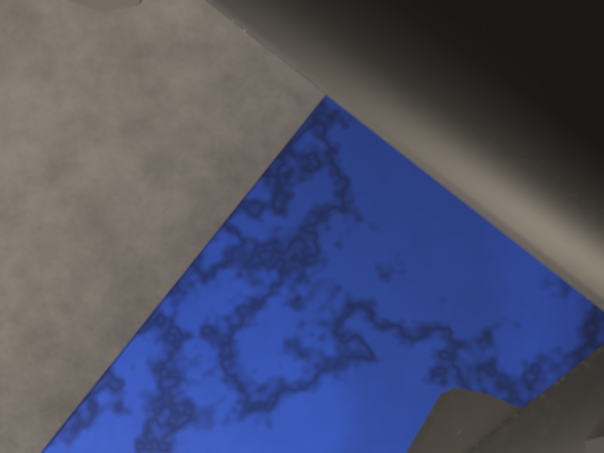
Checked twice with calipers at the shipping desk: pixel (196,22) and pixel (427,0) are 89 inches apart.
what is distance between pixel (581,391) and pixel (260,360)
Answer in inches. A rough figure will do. 28
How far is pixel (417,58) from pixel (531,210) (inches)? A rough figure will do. 2
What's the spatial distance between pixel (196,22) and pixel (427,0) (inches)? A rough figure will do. 89
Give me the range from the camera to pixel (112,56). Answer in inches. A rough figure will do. 105
